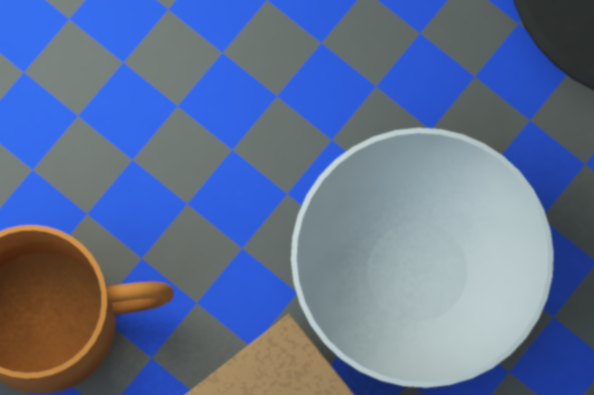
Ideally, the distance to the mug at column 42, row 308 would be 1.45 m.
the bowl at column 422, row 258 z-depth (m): 1.74
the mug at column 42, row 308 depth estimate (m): 1.73
